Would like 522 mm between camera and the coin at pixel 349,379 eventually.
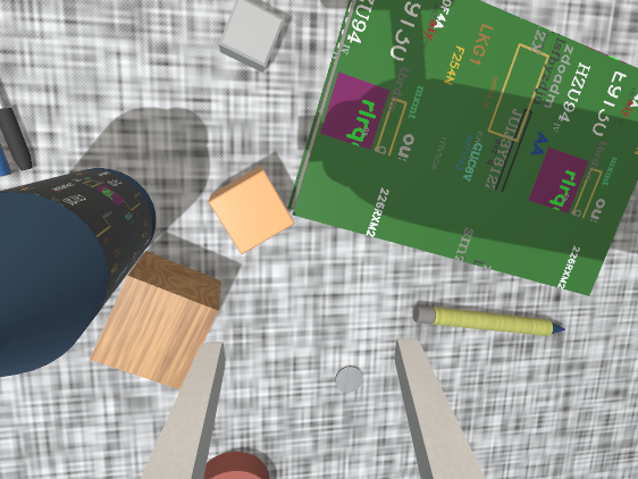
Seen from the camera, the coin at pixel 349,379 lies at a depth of 321 mm.
